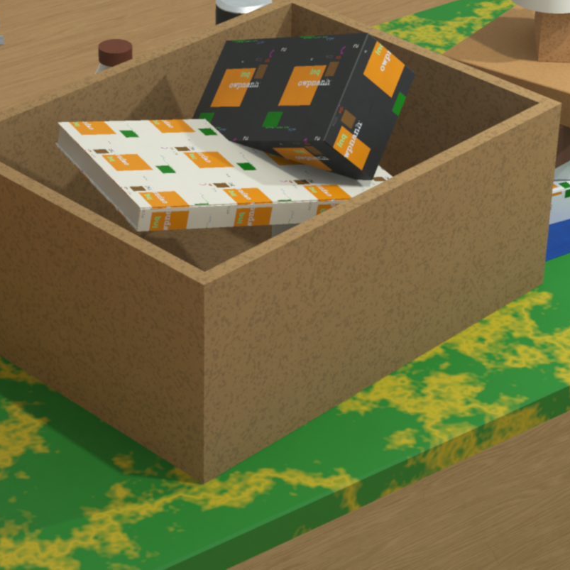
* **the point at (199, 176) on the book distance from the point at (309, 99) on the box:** 0.1 metres.
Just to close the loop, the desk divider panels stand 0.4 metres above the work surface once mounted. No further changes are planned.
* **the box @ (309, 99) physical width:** 0.1 metres.
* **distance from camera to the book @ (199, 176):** 1.5 metres.
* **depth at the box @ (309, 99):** 1.6 metres.
